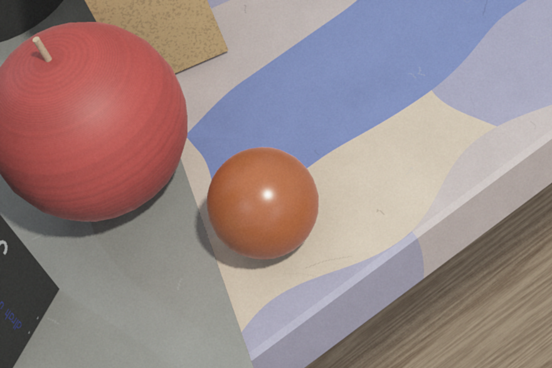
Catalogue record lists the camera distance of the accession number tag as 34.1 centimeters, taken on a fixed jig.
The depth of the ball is 38.9 centimeters.
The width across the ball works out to 3.9 centimeters.
